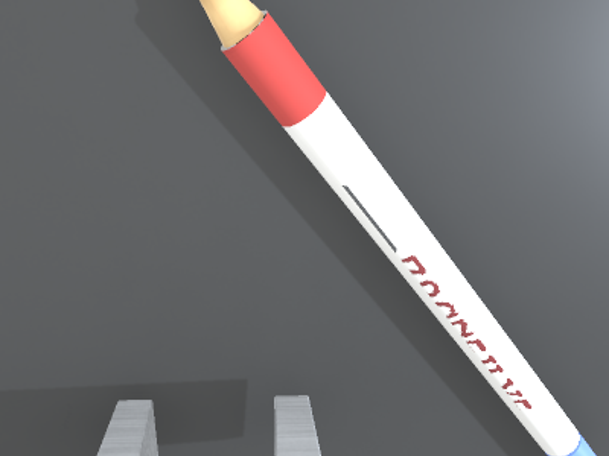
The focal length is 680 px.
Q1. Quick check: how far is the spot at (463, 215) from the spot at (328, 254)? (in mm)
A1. approx. 27 millimeters

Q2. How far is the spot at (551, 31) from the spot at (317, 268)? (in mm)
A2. approx. 58 millimeters

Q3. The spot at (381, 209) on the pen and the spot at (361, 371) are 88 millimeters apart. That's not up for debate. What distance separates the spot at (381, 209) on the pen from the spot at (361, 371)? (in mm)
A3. 88 millimeters

